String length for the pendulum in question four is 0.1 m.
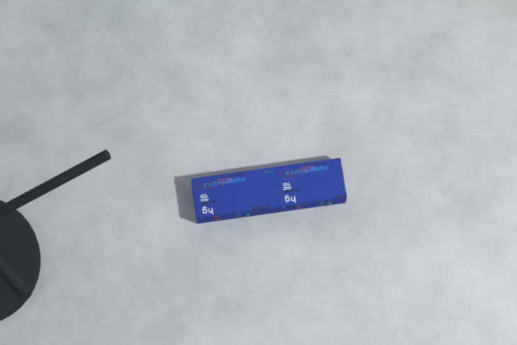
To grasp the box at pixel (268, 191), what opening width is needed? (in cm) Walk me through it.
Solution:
Depth: about 300.8 cm
Endpoints: (266, 168), (272, 213)
Span in the image = sqrt((272 - 266)^2 + (213 - 168)^2) = 45 px
Focal length: about 2670 px
True span = depth * span in the image / focal length = 300.8 * 45 / 2670 = 5.1 cm
